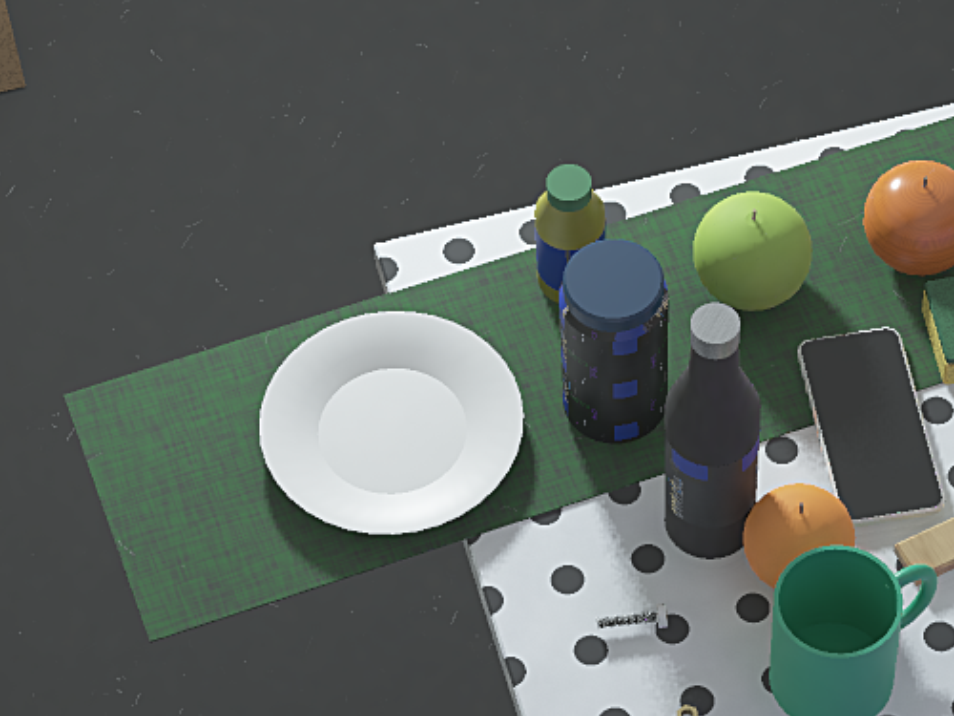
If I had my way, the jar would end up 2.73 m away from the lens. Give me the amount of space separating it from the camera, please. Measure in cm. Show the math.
True size: about 6.7 cm
Edge pixels: (561, 340), (666, 340)
Size in pixels = 666 - 561 = 105 px
Focal length: about 3520 px
Distance from the camera = focal length * true size / size in pixels = 3520 * 6.7 / 105 = 224.6 cm
